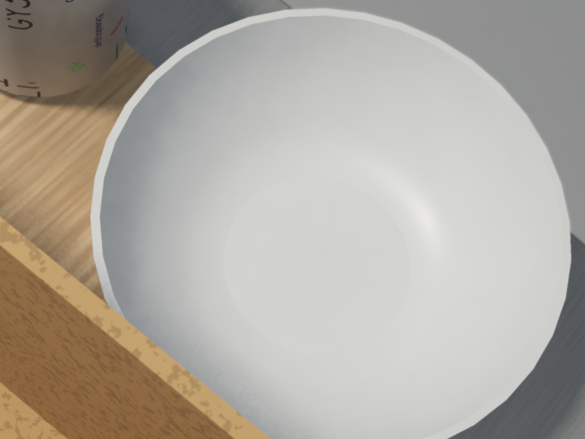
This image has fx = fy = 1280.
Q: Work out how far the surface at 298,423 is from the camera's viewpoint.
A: Roughly 0.432 m from the viewpoint.
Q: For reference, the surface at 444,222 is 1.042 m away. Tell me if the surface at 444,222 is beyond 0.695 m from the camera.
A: yes
